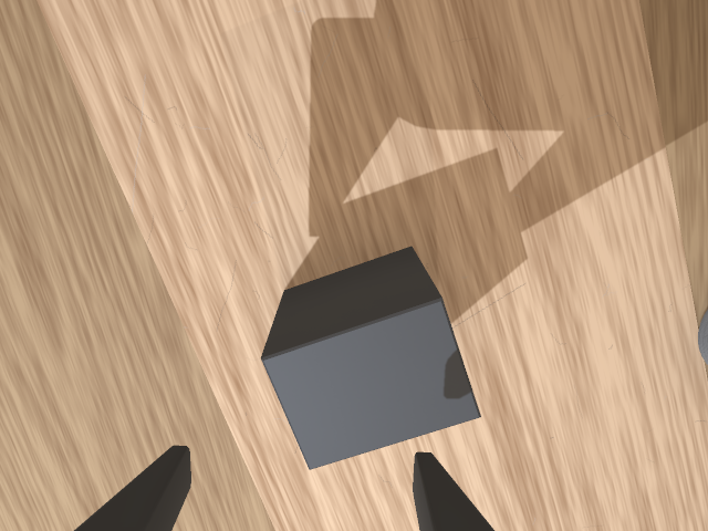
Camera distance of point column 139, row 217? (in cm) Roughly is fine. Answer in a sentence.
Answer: Relative to the camera, point column 139, row 217 sits at a depth of 23 centimetres.
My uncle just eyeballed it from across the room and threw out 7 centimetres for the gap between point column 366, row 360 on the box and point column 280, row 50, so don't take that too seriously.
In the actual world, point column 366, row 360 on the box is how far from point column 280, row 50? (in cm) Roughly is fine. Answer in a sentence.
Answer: In the real scene, point column 366, row 360 on the box and point column 280, row 50 are separated by 13 centimetres, point to point.
